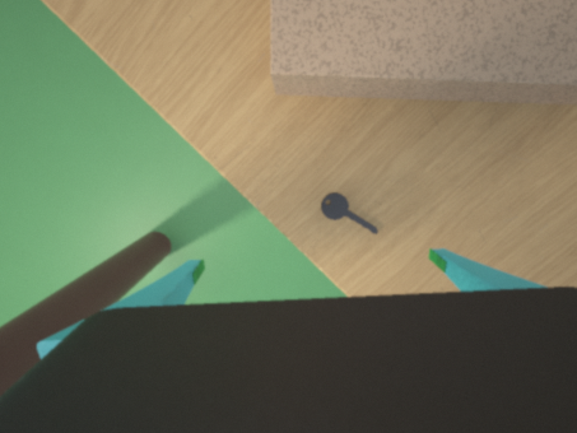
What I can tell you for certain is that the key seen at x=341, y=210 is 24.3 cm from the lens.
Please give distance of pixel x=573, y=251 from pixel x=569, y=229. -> ~2.2 cm
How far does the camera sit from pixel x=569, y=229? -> ~25.1 cm
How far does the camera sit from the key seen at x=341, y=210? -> 24.3 cm
